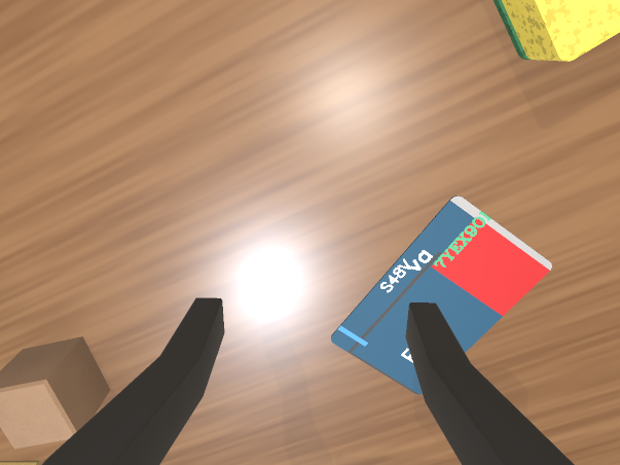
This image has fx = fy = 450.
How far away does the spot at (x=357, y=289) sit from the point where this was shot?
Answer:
~19.7 cm
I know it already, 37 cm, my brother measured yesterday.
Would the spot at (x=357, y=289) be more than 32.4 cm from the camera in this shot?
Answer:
Yes
